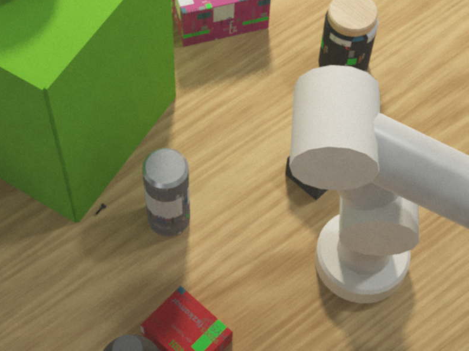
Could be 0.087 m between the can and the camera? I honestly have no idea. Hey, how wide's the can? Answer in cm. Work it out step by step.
Depth ≈ 118.4 cm
Edges: (145, 193), (189, 191)
Span in the image = sqrt((189 - 145)^2 + (193 - 191)^2) = 44 px
Focal length ≈ 1020 px
Real span = depth * span in the image / focal length = 118.4 * 44 / 1020 = 5.1 cm
